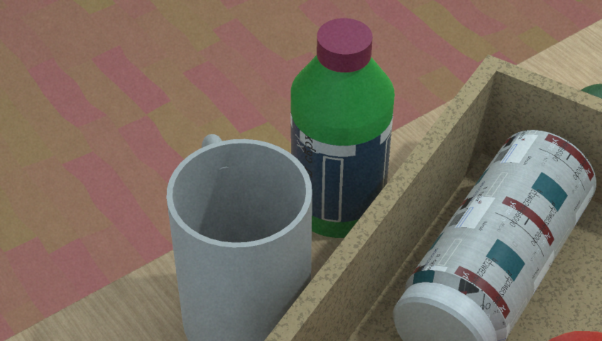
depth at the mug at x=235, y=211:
62.8 cm
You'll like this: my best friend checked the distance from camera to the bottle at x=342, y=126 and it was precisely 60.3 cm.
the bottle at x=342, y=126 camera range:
60.3 cm
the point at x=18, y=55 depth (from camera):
168.5 cm
